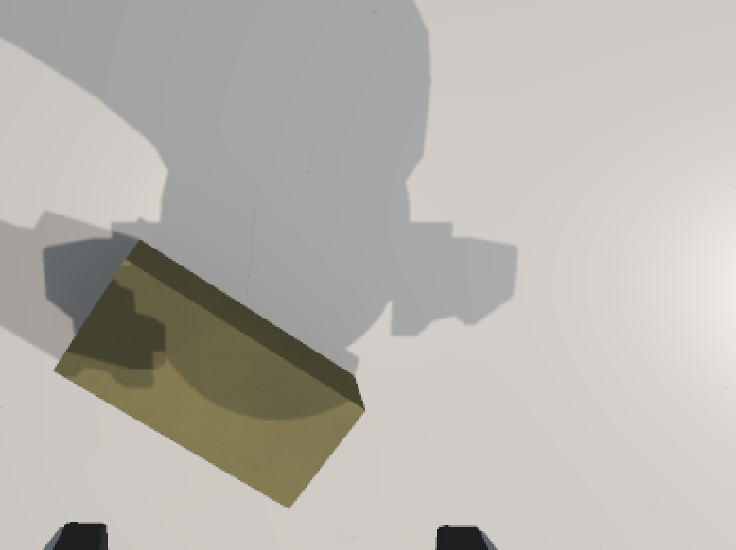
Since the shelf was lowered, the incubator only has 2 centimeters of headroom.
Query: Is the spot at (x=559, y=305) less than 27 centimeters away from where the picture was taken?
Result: yes
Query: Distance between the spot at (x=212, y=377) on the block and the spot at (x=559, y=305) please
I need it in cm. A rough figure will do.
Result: A straight line from the spot at (x=212, y=377) on the block to the spot at (x=559, y=305) would be 11 centimeters long.
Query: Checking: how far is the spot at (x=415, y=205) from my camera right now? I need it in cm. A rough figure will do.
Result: Measured from the camera, the spot at (x=415, y=205) is 21 centimeters away.
